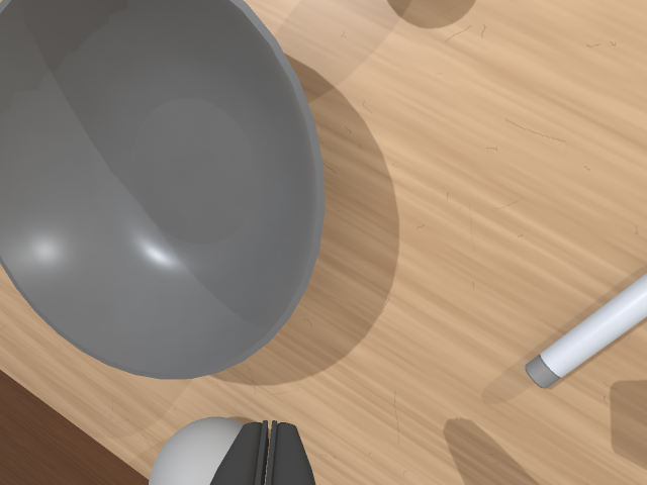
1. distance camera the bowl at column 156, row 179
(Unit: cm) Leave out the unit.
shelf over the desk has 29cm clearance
25.3
